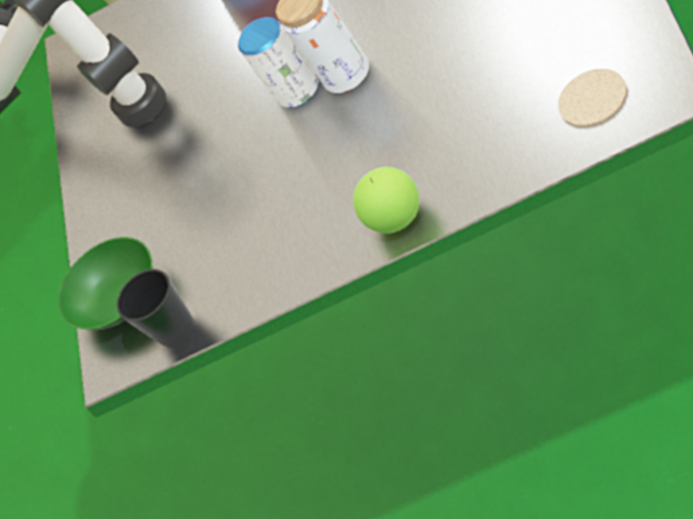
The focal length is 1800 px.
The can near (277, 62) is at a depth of 2.42 metres.
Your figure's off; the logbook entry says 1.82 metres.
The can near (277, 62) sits 1.82 metres from the camera.
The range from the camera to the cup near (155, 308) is 1.77 metres.
